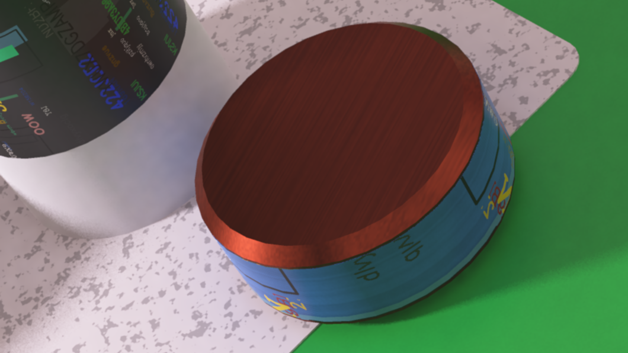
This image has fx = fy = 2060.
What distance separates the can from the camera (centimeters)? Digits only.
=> 54.5
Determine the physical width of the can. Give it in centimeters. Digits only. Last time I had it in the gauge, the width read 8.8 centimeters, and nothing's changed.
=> 8.8
